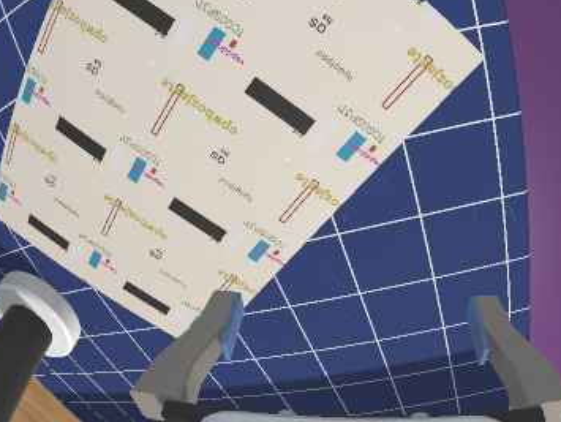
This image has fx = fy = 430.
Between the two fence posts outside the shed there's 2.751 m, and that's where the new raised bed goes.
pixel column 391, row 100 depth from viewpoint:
0.206 m
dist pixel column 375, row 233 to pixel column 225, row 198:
0.092 m
